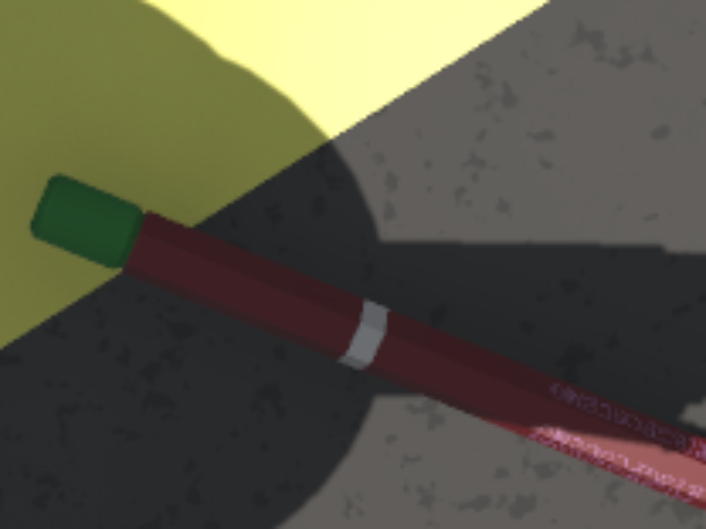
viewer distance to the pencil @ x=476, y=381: 200 mm
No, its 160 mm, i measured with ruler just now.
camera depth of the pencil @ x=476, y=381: 160 mm
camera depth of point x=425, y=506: 171 mm
